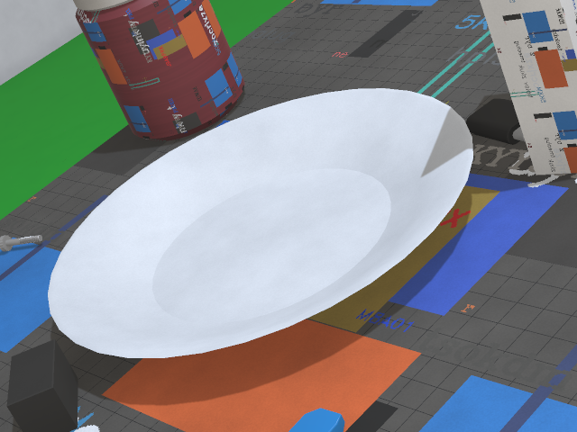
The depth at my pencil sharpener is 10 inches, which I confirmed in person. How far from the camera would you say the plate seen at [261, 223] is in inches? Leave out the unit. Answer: 26.2
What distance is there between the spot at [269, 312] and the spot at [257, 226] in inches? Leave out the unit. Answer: 3.3
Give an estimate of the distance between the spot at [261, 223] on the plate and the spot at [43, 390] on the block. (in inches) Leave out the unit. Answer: 6.1
